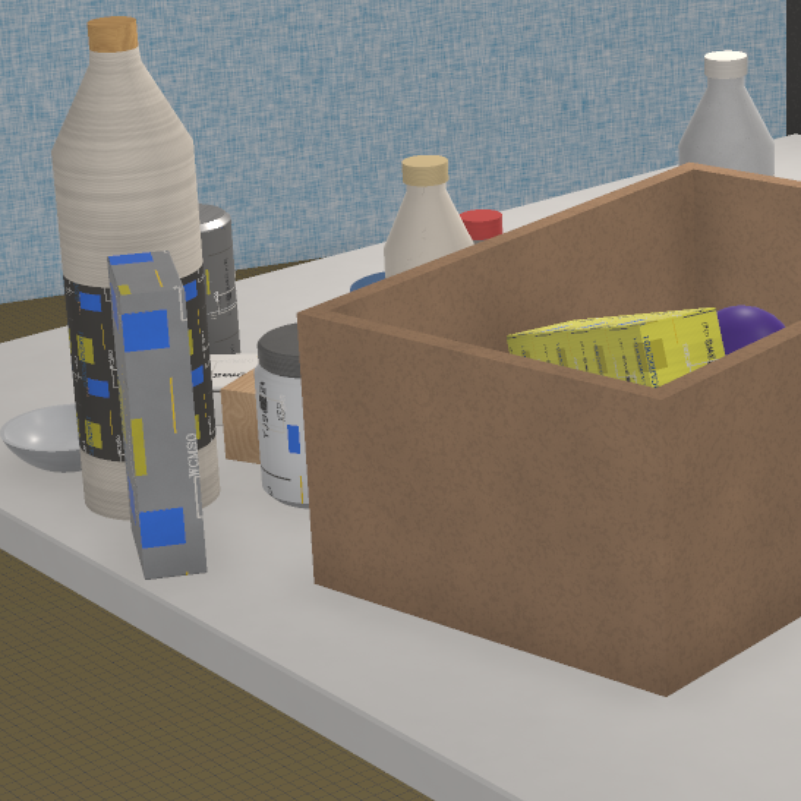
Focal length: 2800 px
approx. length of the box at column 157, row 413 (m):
0.19
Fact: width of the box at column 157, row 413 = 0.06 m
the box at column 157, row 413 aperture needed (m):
0.06
